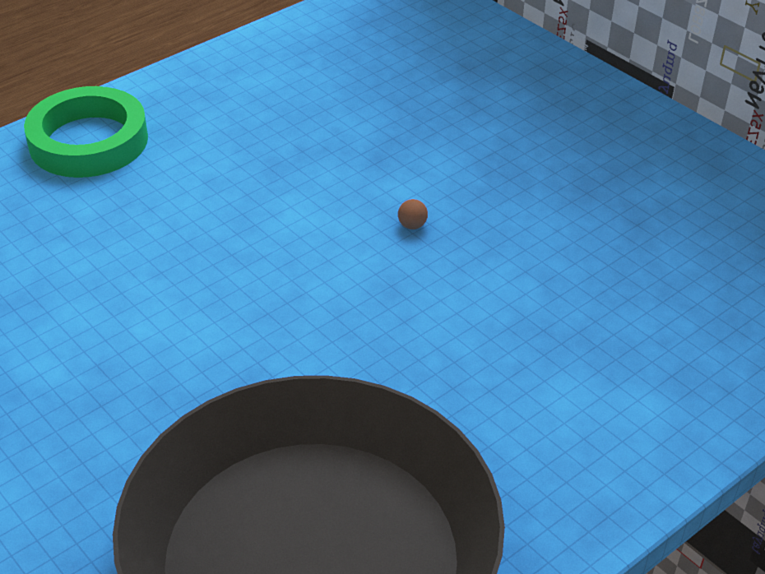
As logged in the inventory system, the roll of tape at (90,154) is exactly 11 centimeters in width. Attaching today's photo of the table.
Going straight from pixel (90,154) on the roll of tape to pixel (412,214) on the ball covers 30.2 centimeters.
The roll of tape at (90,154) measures 11 centimeters across.
